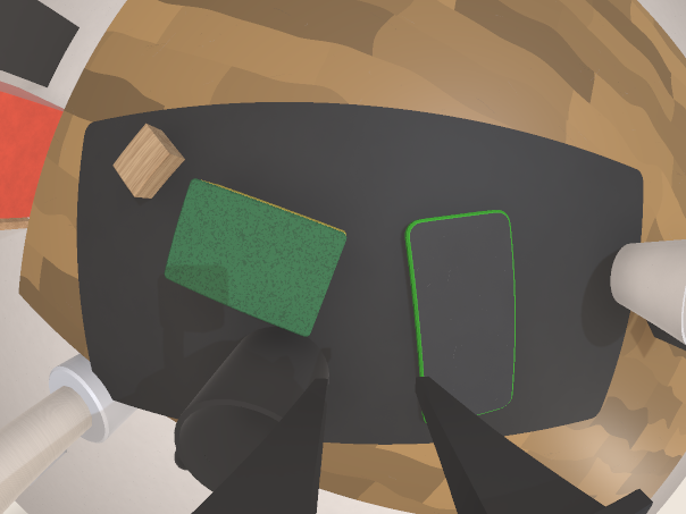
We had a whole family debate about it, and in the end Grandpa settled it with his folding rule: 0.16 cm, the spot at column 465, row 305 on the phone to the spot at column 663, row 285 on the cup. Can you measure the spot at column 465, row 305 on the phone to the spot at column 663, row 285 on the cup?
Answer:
Roughly 0.16 m. The 0.16 cm figure must have the wrong number or unit.
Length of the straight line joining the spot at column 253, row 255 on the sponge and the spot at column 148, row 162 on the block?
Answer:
0.104 m.
